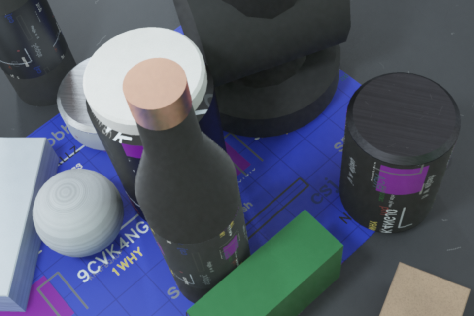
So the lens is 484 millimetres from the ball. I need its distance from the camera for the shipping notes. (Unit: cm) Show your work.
Depth = 48.4 cm, as given
So the depth is 48.4 cm.
